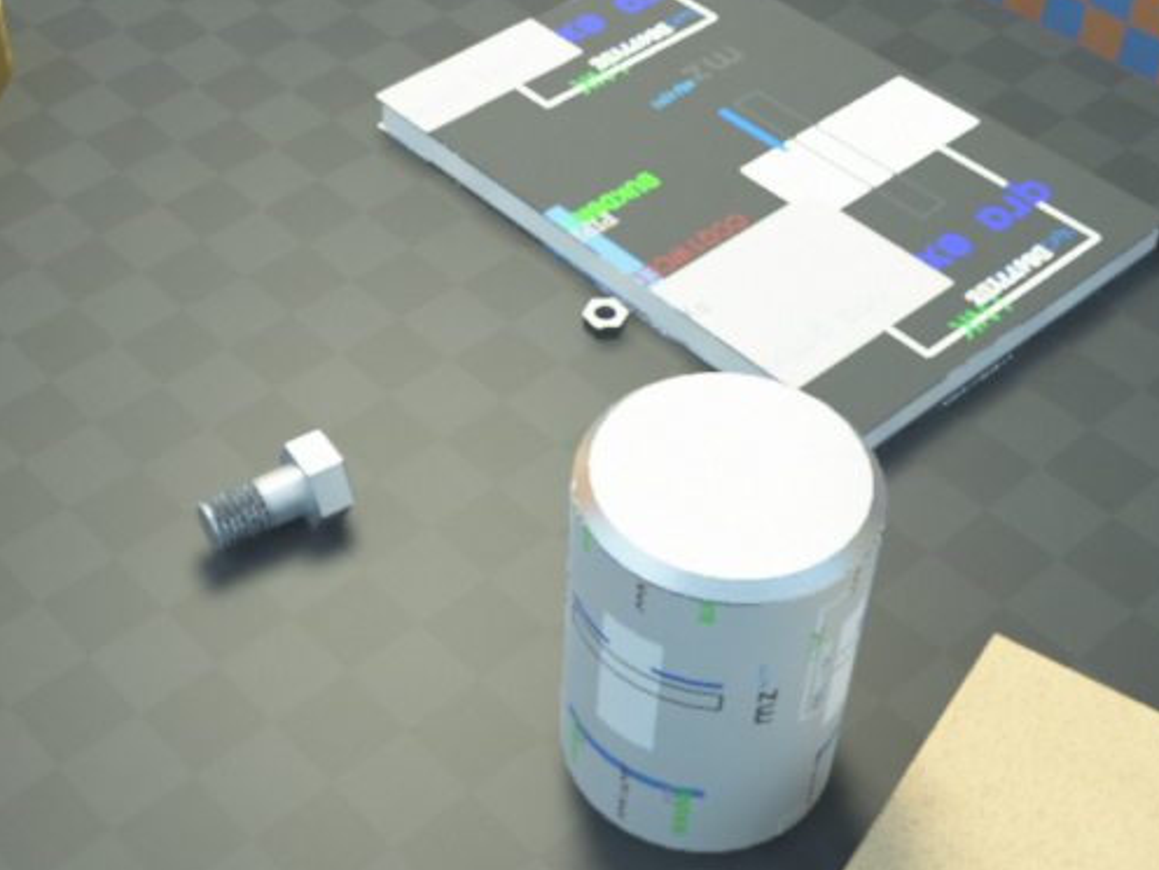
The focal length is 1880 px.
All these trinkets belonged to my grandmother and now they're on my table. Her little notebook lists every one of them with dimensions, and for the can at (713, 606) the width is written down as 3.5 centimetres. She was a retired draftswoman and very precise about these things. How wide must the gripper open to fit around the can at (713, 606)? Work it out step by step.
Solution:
True span = 3.5 cm (given)
So the width is 3.5 cm.
